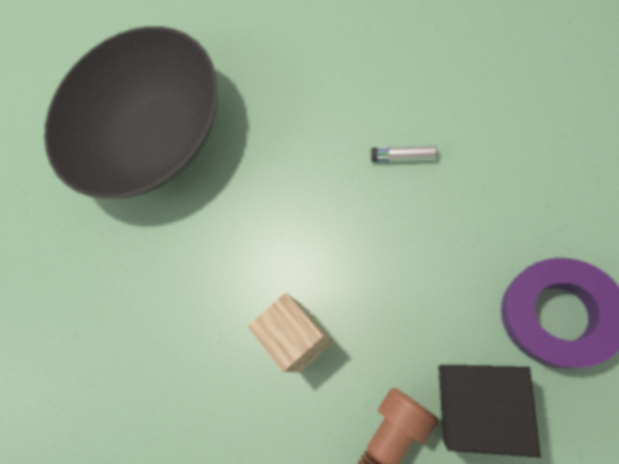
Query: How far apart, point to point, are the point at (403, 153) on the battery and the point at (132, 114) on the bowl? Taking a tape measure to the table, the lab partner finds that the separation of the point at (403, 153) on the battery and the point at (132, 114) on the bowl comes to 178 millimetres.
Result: It comes to 178 millimetres.
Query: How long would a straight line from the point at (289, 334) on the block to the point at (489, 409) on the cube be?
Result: 84 millimetres
